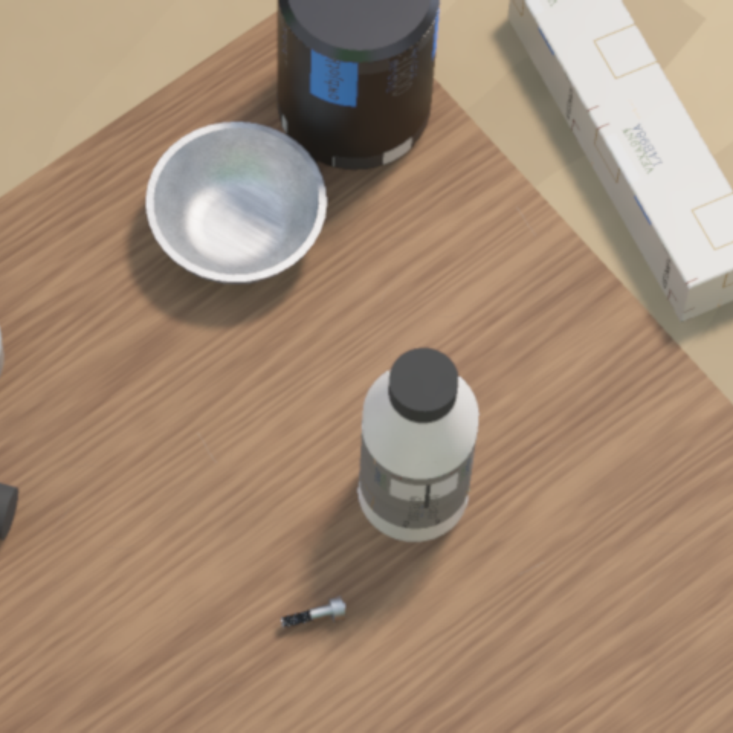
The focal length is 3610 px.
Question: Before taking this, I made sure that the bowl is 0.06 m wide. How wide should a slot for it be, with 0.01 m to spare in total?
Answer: That would be 0.07 m.

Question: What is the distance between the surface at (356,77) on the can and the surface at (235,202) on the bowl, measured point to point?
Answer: Straight line: 0.08 m.

